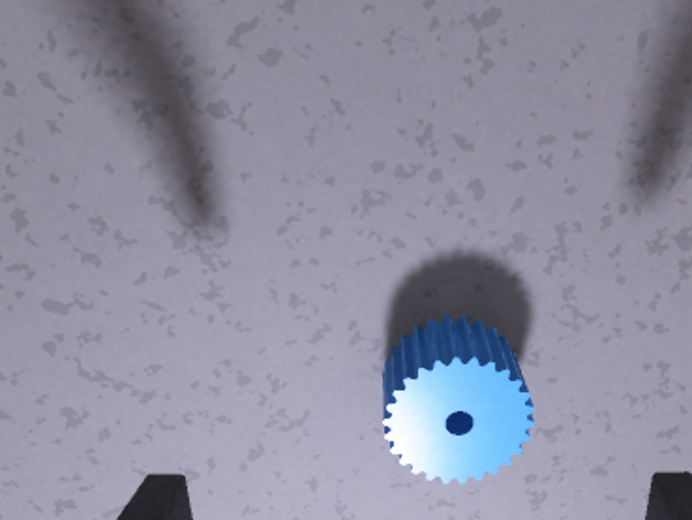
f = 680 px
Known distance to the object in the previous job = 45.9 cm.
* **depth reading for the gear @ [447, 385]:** 15.4 cm
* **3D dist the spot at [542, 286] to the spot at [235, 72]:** 8.8 cm
